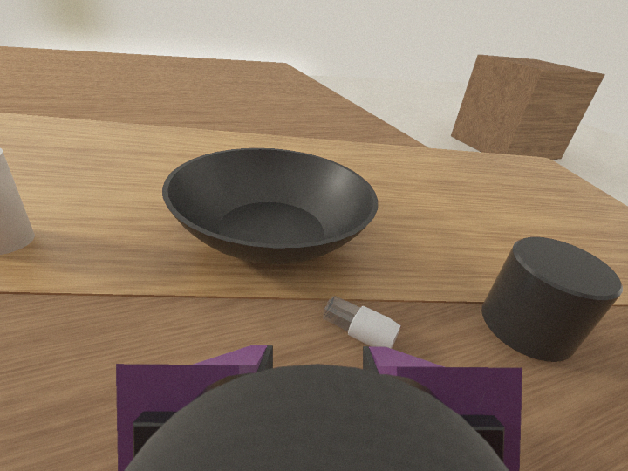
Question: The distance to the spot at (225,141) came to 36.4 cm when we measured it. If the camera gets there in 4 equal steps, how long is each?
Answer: 9.1 cm.

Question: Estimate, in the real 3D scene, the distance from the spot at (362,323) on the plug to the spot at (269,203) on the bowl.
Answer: Around 12.6 cm.

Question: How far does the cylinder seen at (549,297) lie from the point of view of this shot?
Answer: Around 15.5 cm.

